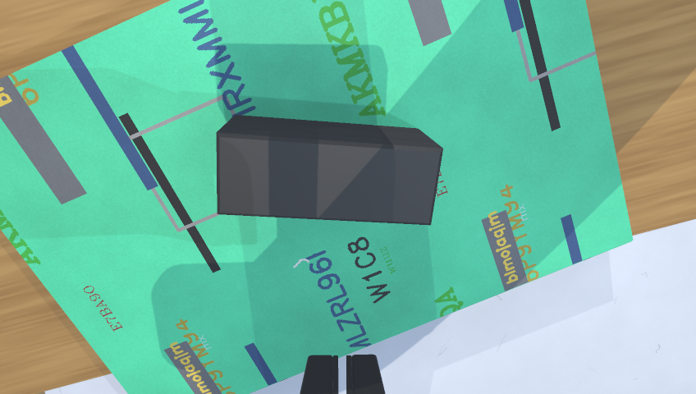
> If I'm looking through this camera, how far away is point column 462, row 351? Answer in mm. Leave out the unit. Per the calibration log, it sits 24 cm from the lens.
240
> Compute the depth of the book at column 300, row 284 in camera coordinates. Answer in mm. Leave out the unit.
196
